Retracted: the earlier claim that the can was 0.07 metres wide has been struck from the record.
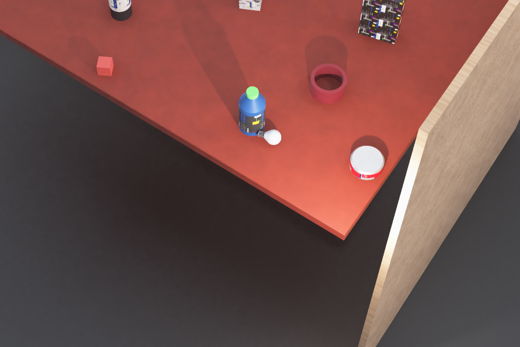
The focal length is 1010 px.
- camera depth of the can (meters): 2.51
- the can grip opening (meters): 0.09
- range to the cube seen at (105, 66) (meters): 2.67
